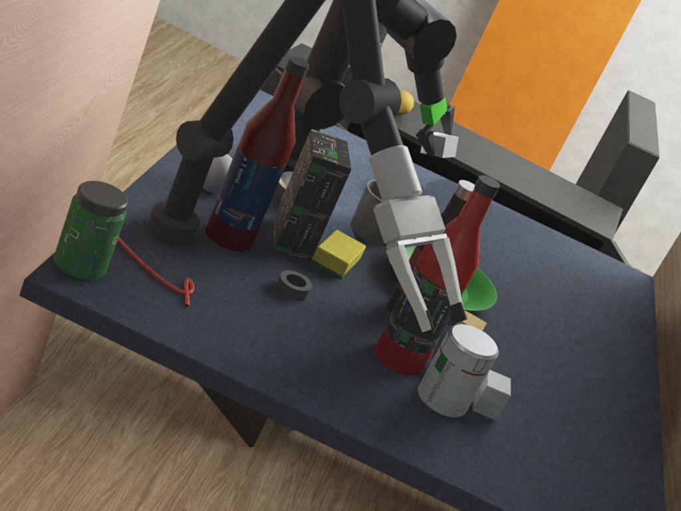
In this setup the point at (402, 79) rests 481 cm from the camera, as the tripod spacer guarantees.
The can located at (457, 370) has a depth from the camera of 152 cm.
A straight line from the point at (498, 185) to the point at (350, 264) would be 35 cm long.
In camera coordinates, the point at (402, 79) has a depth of 481 cm.
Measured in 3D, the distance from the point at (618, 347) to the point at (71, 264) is 95 cm.
